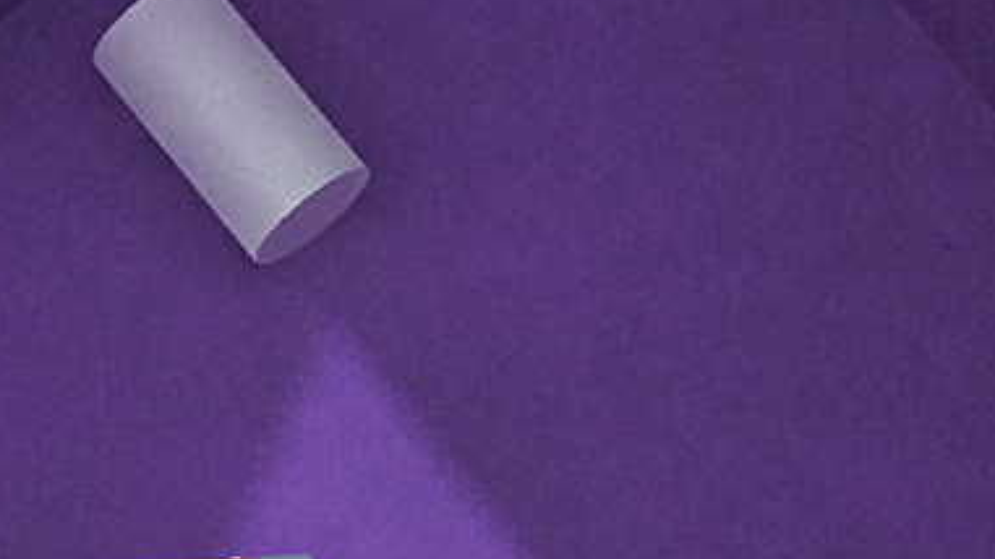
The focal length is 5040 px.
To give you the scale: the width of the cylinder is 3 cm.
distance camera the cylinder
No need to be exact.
105 cm
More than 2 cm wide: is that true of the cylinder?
yes
